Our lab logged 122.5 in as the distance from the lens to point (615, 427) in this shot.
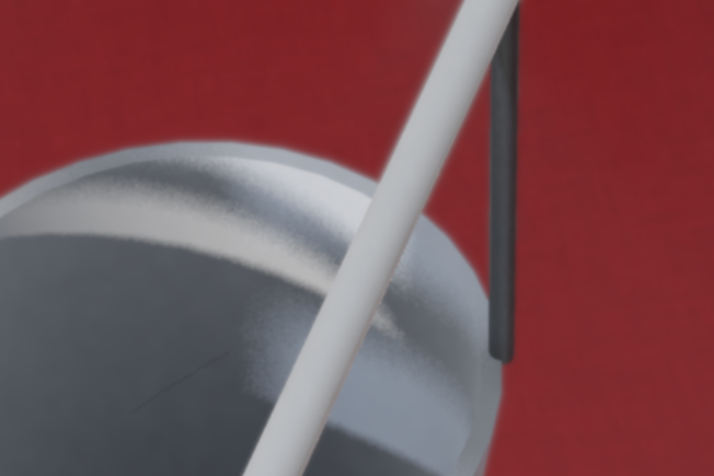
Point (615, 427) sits 122.5 in from the camera.
